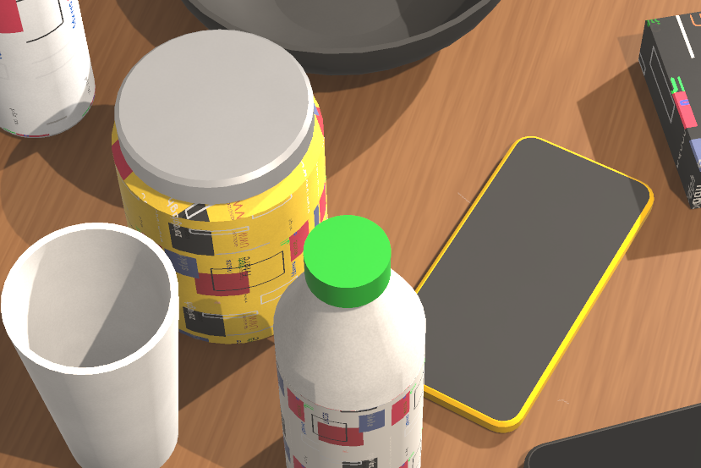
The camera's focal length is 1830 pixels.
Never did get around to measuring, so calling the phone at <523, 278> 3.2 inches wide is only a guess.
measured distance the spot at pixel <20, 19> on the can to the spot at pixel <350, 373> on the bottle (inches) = 9.5
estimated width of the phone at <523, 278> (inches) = 2.7
